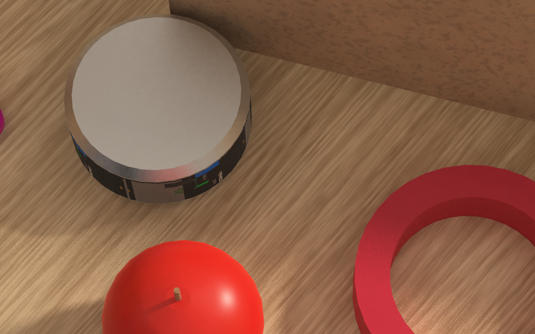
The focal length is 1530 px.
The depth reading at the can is 69 centimetres.
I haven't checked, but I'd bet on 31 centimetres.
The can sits 69 centimetres from the camera.
